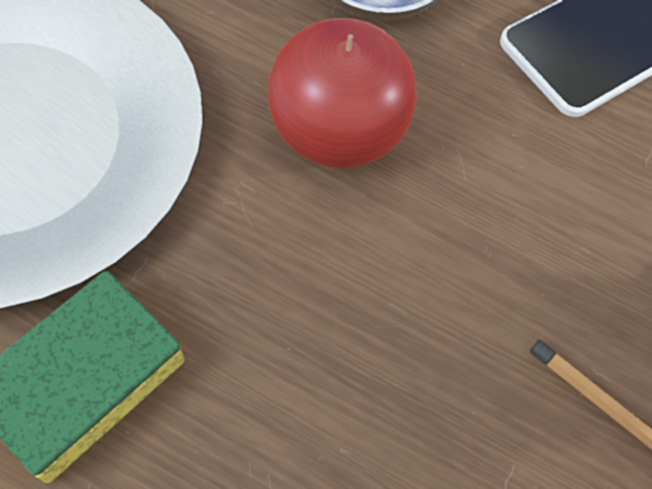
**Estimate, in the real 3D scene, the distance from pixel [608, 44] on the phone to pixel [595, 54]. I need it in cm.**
As the crow flies, pixel [608, 44] on the phone to pixel [595, 54] is 1.4cm.

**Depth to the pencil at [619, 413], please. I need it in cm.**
In camera coordinates, the pencil at [619, 413] has a depth of 40.2cm.

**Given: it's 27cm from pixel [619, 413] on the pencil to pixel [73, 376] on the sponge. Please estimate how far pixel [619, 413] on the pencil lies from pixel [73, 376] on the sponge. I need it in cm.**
The direct distance between pixel [619, 413] on the pencil and pixel [73, 376] on the sponge works out to 27cm.

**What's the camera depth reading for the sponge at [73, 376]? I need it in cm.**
The distance from the camera to the sponge at [73, 376] is 36.8cm.

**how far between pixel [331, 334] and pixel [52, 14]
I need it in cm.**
The Euclidean distance from pixel [331, 334] to pixel [52, 14] measures 26.1cm.

